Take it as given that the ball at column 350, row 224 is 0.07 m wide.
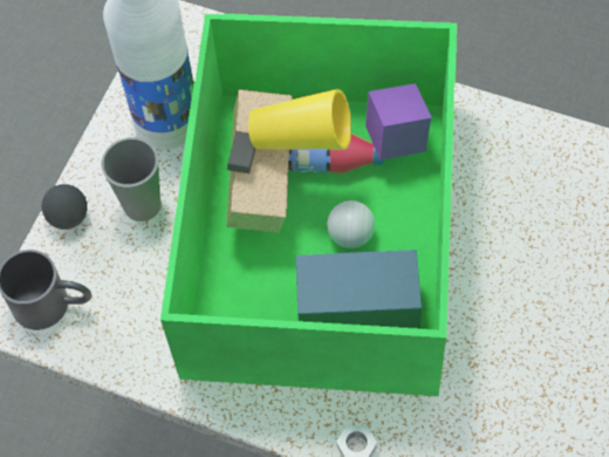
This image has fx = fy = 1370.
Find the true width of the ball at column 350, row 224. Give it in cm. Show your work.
Physical span = 7.0 cm (from the question)
So the width is 7.0 cm.
